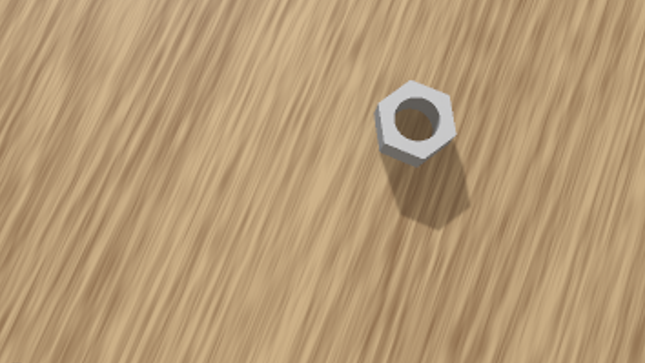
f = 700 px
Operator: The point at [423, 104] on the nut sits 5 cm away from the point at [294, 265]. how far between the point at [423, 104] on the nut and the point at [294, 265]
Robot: 5 cm
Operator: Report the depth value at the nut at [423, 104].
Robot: about 17 cm
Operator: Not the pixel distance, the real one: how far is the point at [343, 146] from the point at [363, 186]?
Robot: about 1 cm
